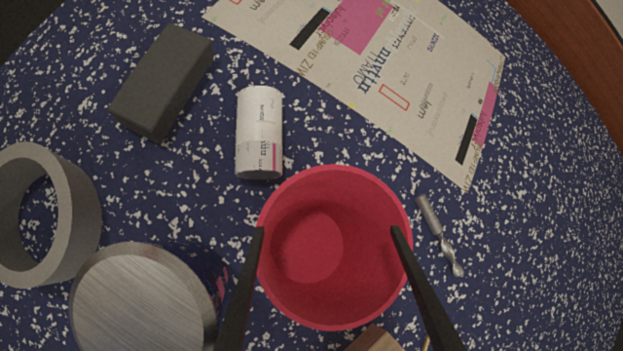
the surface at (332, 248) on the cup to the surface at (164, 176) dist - 13.6 centimetres
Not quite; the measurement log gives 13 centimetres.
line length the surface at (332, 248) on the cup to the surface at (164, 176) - 13 centimetres
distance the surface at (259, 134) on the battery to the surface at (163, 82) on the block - 7.7 centimetres
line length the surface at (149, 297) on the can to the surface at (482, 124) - 31.5 centimetres
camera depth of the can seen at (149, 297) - 7.8 centimetres
